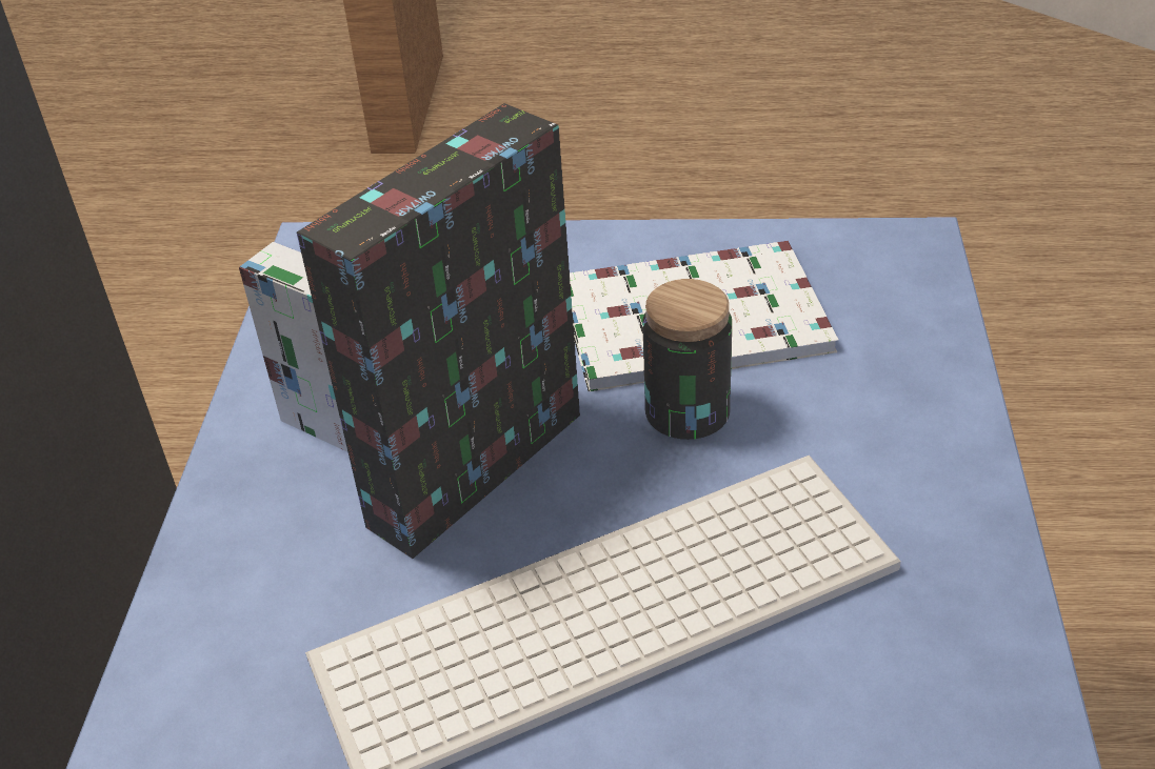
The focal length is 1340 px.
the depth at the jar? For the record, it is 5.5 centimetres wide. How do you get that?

Actual size ≈ 5.5 cm (your figure)
Opposite edges: (643, 359), (731, 359)
Size in the image = 731 − 643 = 88 px
Distance from the camera = focal length × actual size / size in the image = 1340 × 5.5 / 88 = 83.8 cm
